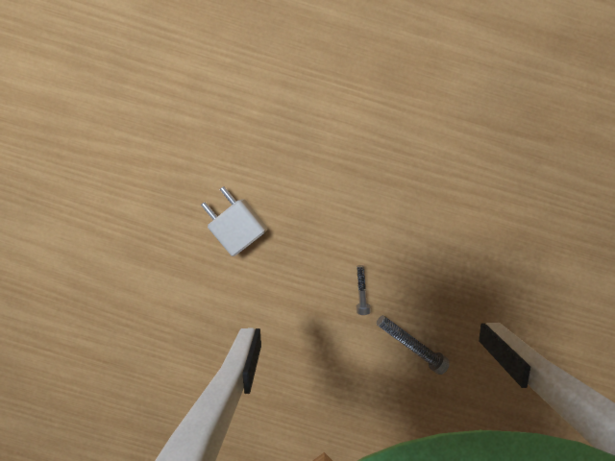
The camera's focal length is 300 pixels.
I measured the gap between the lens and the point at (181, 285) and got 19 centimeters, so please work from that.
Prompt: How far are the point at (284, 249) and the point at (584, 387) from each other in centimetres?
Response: 13.8 centimeters.

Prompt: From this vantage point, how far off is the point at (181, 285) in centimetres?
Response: 19 centimeters.

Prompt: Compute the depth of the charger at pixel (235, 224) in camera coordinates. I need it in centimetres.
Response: 16.8 centimeters.

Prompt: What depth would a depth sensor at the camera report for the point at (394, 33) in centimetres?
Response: 16 centimeters.

